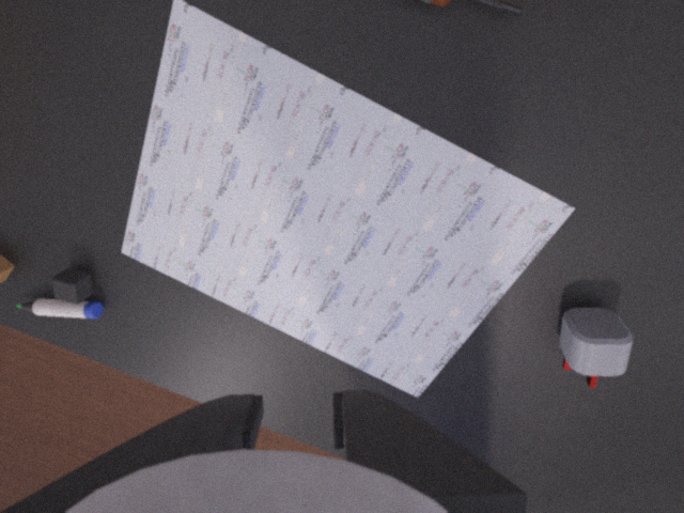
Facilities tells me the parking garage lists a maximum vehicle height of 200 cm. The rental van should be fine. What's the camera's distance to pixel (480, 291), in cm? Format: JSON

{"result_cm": 31.7}

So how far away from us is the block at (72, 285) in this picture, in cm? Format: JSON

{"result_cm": 36}

